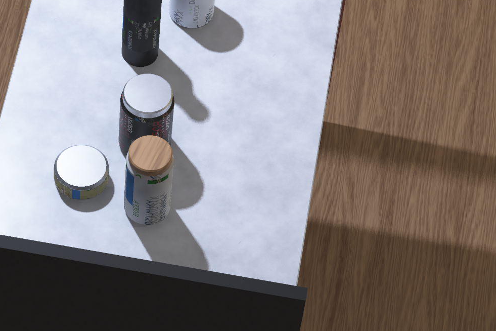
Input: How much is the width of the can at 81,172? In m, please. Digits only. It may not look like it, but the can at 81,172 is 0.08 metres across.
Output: 0.08
